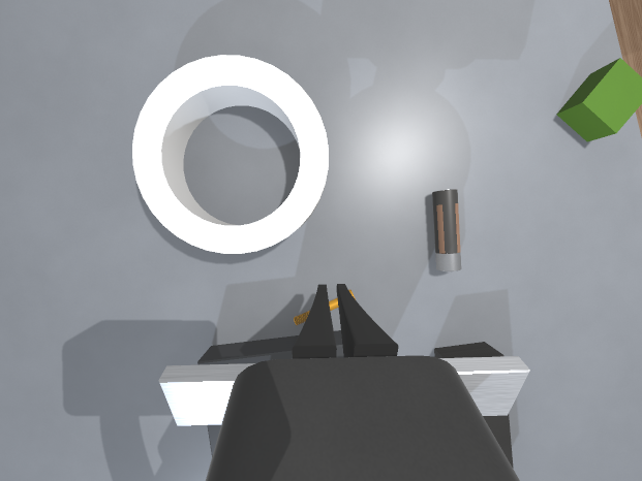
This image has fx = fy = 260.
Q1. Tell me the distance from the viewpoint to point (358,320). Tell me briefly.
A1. 10 cm, roughly.

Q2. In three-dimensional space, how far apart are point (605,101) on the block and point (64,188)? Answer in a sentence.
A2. My estimate is 33.3 cm.

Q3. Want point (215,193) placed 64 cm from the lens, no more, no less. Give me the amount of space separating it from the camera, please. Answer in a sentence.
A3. I'd estimate 16.6 cm.

